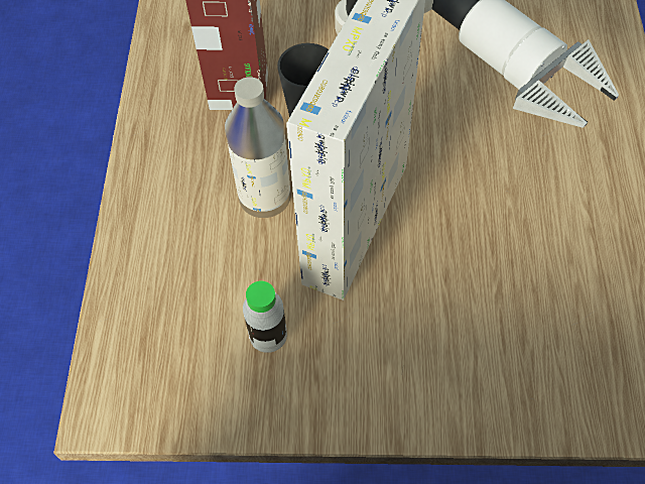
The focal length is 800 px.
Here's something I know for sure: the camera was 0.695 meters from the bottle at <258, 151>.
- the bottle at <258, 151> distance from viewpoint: 0.695 meters
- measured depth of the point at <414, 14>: 0.606 meters
